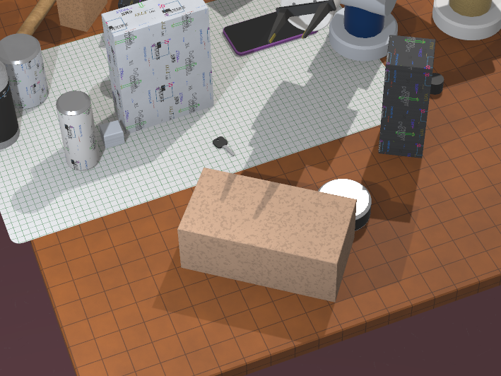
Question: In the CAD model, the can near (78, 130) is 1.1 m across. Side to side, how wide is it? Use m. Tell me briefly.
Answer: Roughly 0.05 m. The 1.1 m figure must have the wrong number or unit.

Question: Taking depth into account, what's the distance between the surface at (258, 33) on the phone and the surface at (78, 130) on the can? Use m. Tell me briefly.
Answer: I'd say 0.43 m.

